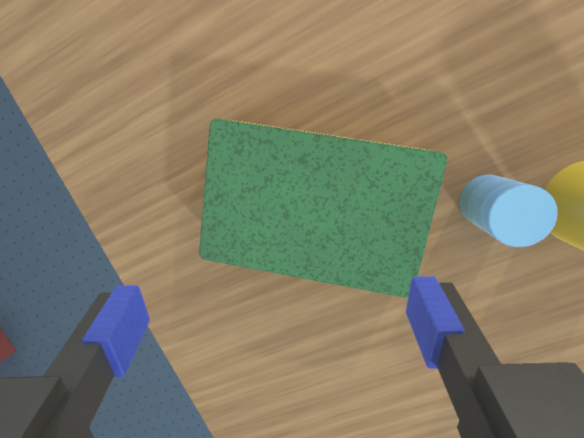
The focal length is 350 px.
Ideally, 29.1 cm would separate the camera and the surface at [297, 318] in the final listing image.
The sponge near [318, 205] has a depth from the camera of 17 cm.
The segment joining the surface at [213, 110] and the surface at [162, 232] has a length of 8 cm.
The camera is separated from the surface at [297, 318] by 21.9 cm.
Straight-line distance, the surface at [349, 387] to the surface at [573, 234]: 15 cm.
